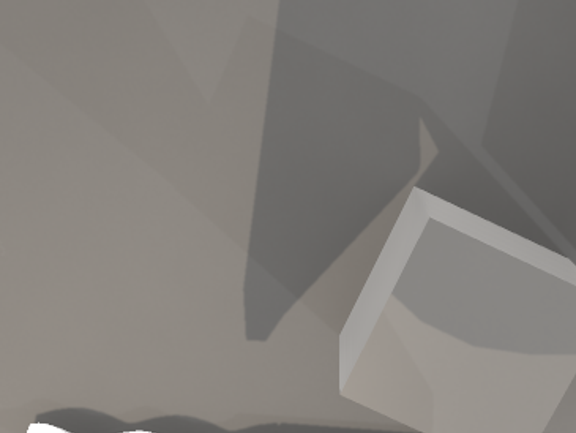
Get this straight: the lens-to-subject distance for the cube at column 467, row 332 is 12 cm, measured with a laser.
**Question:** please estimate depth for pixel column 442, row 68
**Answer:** About 13.9 cm

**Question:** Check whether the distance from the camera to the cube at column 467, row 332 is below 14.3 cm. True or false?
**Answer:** True

